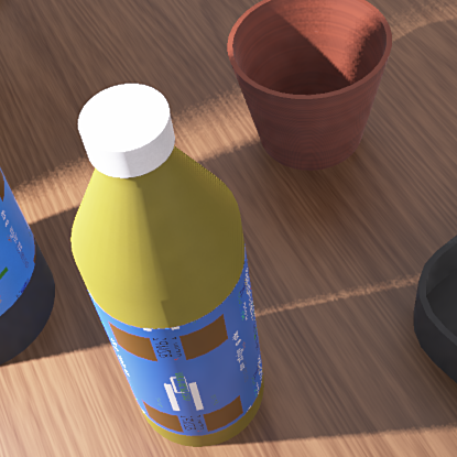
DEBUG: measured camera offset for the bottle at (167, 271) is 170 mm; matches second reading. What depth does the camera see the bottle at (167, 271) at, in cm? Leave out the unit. 17
